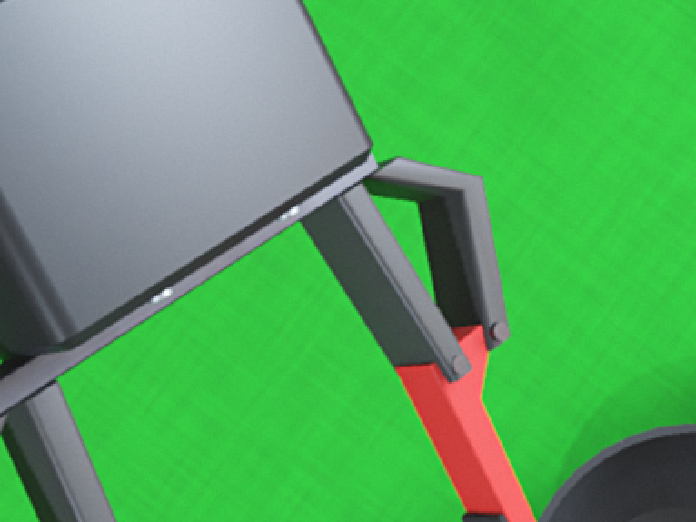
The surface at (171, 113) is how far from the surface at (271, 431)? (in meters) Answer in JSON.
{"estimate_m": 0.282}
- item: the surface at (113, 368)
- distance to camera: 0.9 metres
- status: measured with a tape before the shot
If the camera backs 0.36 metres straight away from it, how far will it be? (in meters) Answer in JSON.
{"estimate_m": 1.26}
